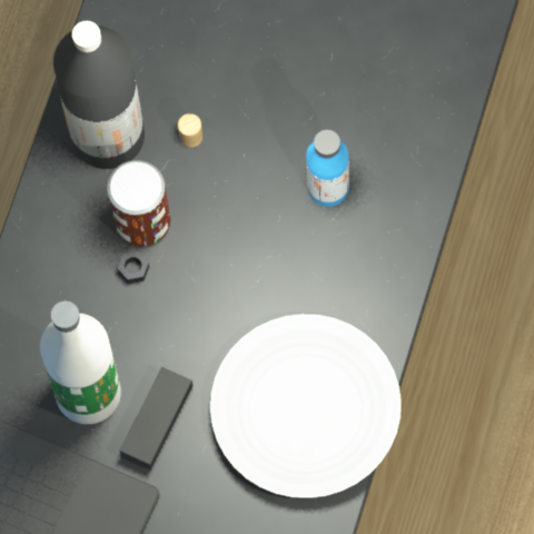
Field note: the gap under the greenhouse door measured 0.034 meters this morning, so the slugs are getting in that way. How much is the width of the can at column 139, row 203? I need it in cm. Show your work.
Distance: about 357.4 cm
Opposite edges: (111, 209), (165, 198)
Size in the image = sqrt((165 - 111)^2 + (209 - 198)^2) = 55 px
Focal length: about 3120 px
Physical size = distance * size in the image / focal length = 357.4 * 55 / 3120 = 6.3 cm
